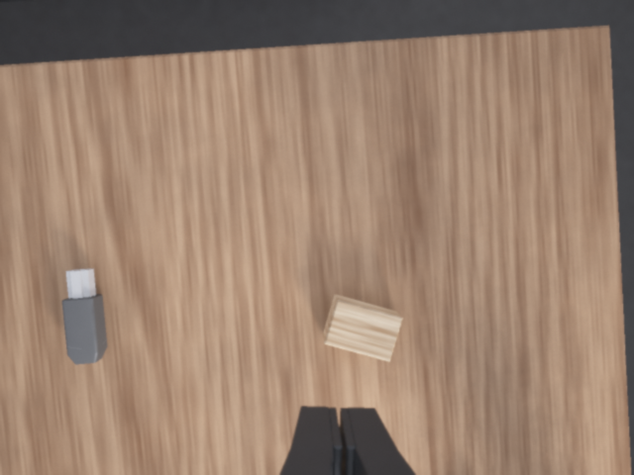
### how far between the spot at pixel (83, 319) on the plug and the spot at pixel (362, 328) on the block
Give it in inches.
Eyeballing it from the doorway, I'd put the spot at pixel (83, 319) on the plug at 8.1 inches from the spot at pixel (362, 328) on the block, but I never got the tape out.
Looks like 5.9 inches.

